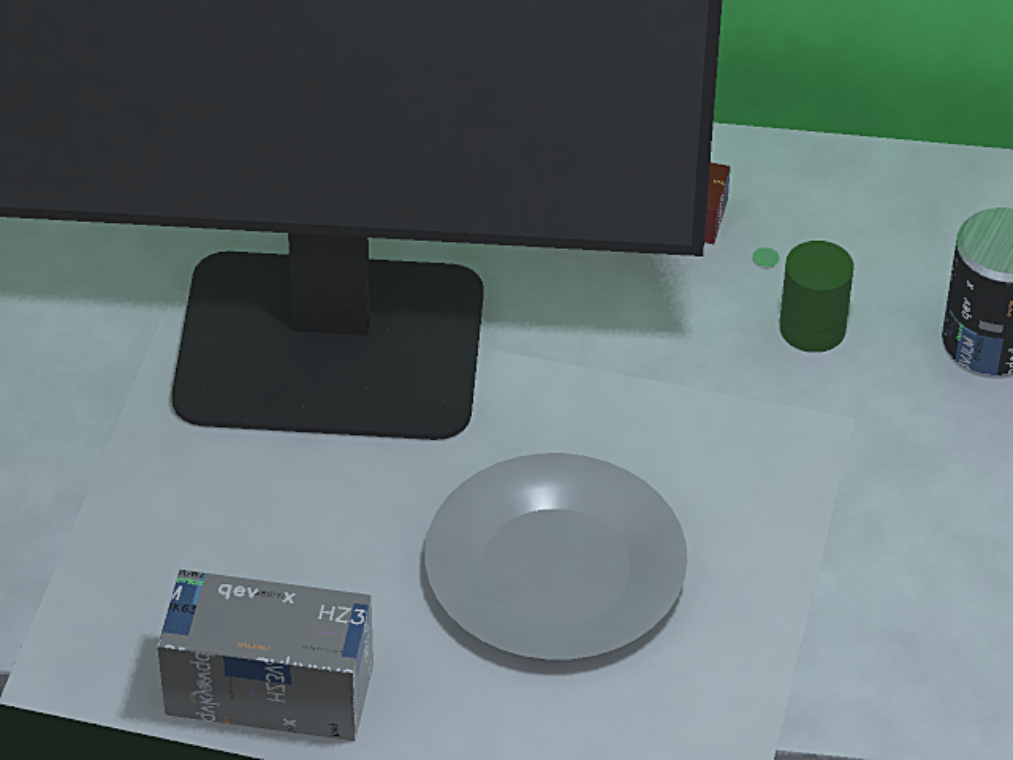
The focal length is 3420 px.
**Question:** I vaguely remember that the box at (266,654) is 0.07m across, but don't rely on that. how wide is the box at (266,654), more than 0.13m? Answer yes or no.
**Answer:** No

